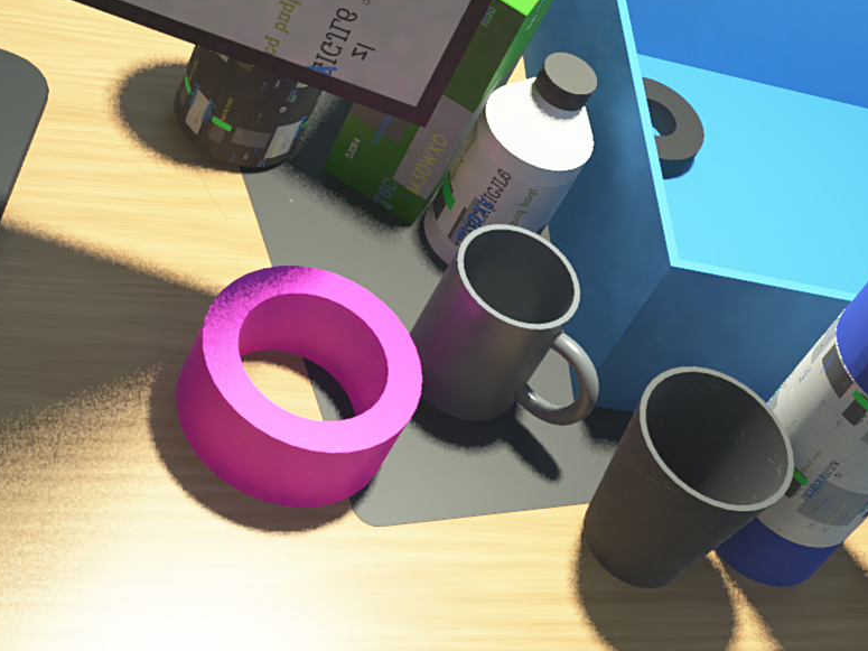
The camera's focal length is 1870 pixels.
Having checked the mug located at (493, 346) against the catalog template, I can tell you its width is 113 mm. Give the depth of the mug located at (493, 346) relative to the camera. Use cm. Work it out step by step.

Physical size ≈ 11.3 cm, as given
Edge pixels: (415, 346), (572, 317)
Size in pixels = √((572 − 415)² + (346 − 317)²) = 160 px
Distance = focal length × physical size ÷ size in pixels = 1870 × 11.3 ÷ 160 = 132.1 cm
